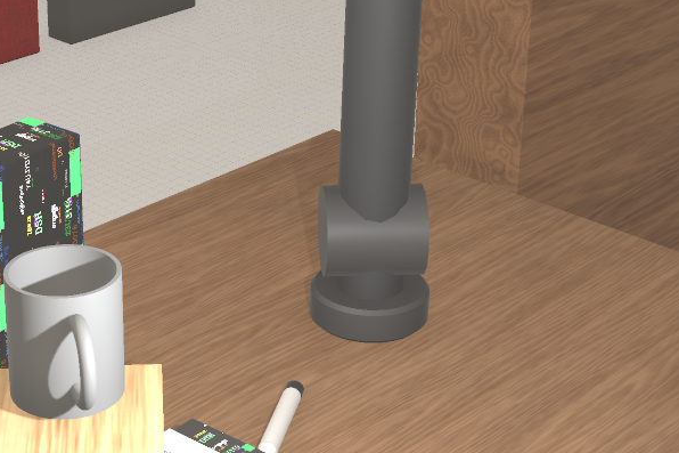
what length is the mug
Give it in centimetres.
11cm

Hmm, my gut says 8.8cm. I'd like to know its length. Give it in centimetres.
11cm

